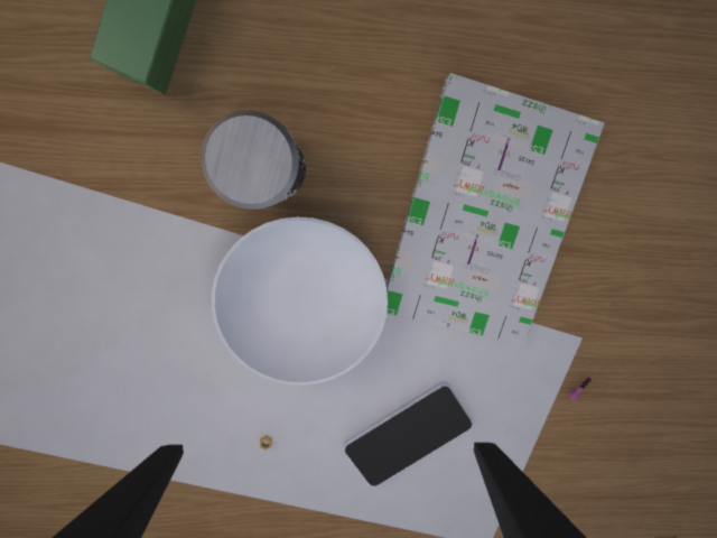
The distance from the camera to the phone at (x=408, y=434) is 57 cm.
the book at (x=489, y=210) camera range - 51 cm
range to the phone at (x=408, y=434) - 57 cm
